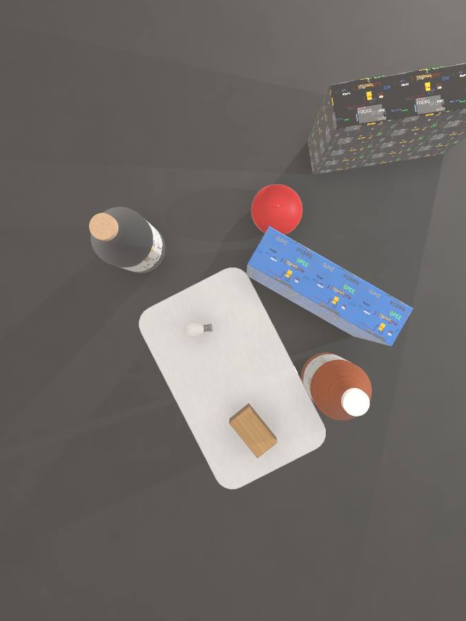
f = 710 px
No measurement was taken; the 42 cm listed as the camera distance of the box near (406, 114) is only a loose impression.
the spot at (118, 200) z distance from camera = 110.5 cm
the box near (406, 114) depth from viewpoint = 81.8 cm
